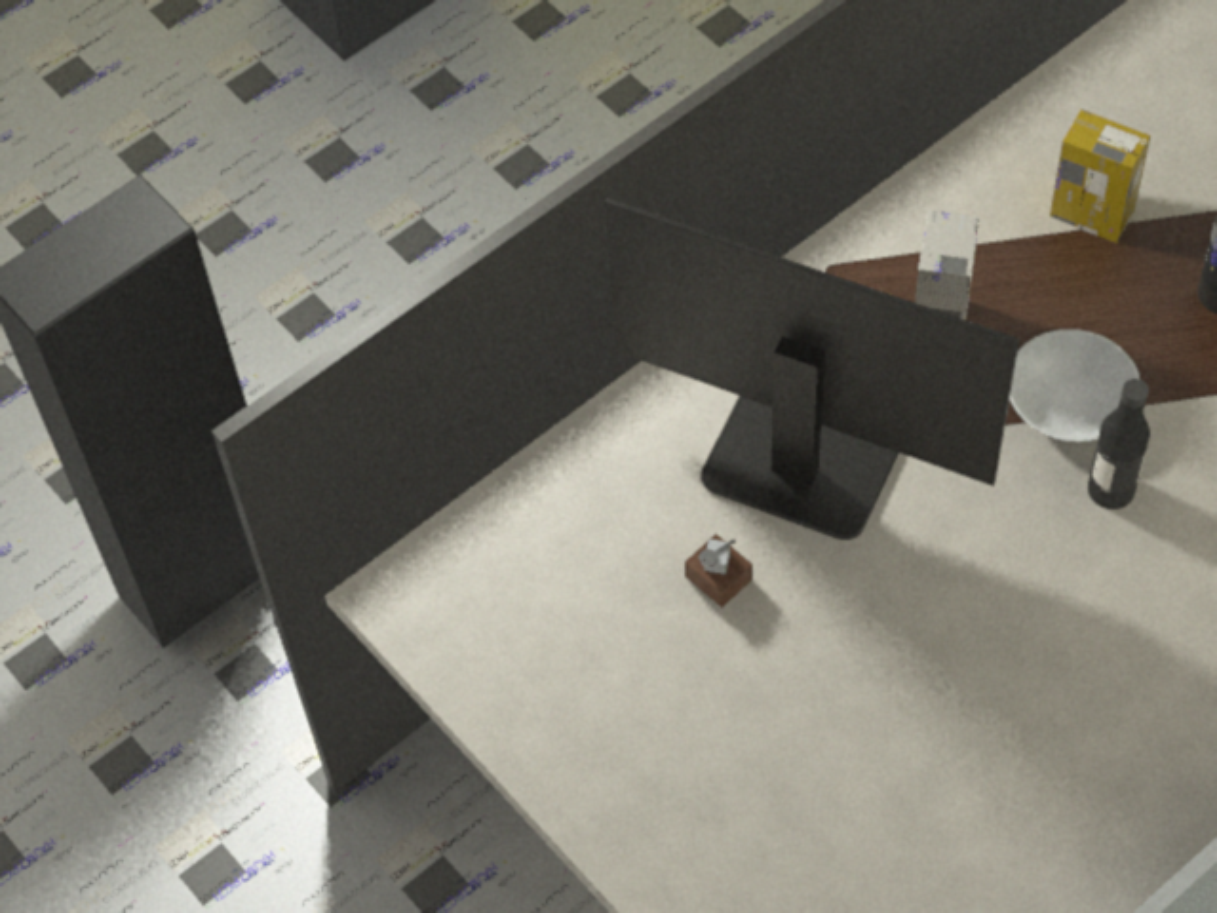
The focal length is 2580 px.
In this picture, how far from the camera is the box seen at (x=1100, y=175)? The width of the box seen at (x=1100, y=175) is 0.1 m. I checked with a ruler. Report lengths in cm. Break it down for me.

Real span = 10.0 cm (given)
Opposite edges: (1059, 160), (1137, 190)
Apparent span = sqrt((1137 - 1059)^2 + (190 - 160)^2) = 84 px
Distance from the camera = focal length * real span / apparent span = 2580 * 10.0 / 84 = 307.1 cm
